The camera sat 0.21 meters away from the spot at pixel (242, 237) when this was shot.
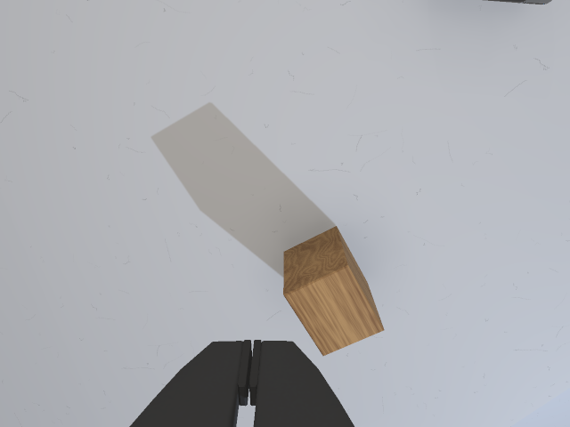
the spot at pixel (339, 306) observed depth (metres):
0.18
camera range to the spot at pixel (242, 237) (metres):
0.21
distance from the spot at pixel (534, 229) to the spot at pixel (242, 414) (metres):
0.2
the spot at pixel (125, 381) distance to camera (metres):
0.25
